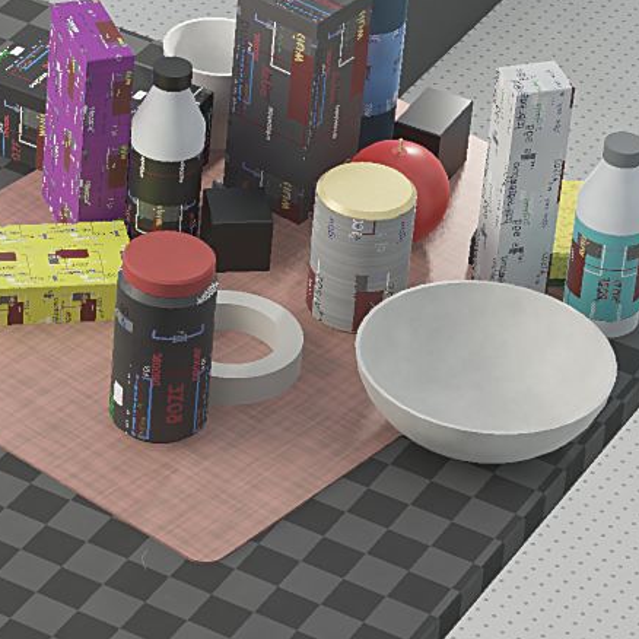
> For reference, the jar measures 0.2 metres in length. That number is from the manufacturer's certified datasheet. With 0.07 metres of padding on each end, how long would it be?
0.34 metres
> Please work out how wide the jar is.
0.09 metres
